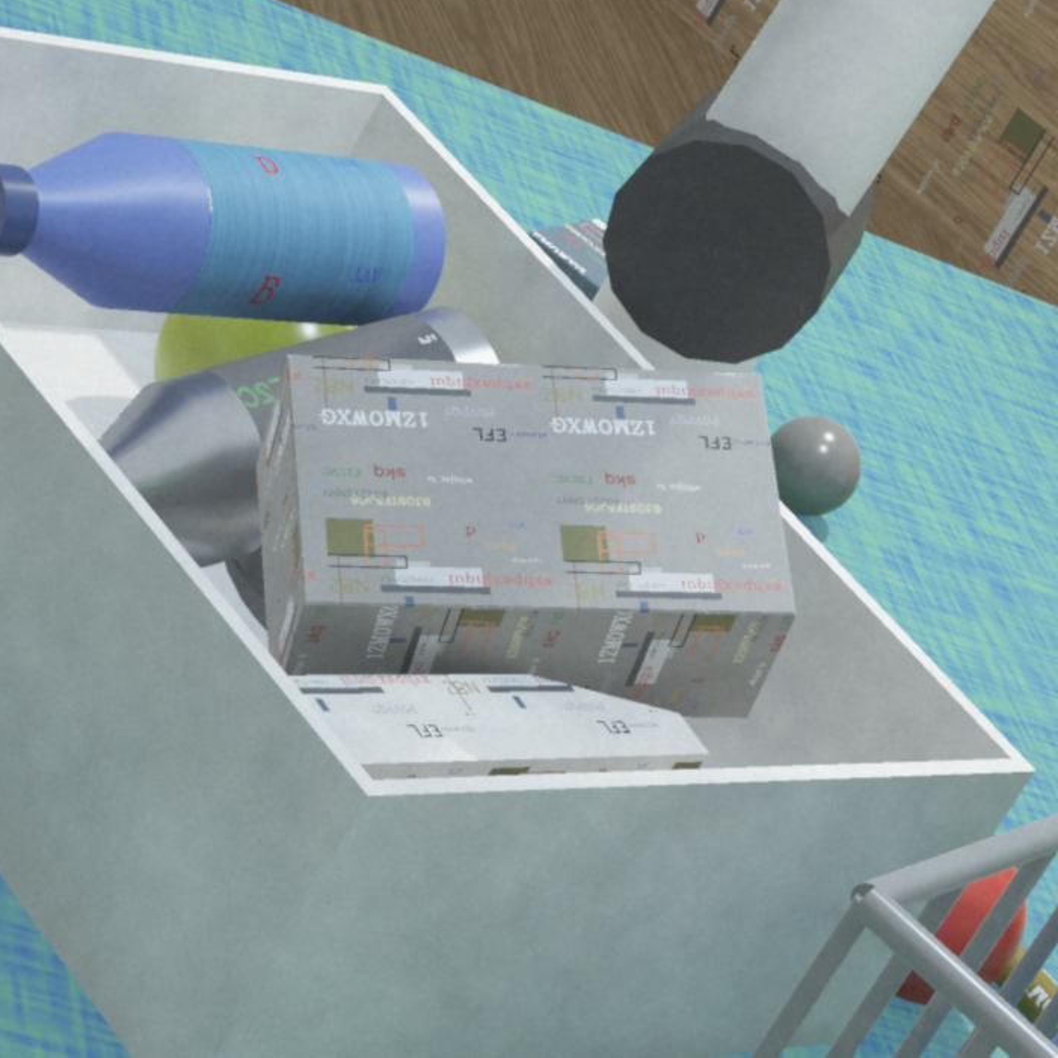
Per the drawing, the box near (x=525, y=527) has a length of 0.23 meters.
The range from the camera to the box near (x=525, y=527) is 1.71 meters.
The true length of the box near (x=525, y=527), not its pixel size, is 0.23 meters.
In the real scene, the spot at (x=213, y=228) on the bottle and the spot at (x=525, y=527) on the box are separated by 0.24 meters, point to point.
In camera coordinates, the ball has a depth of 2.33 meters.
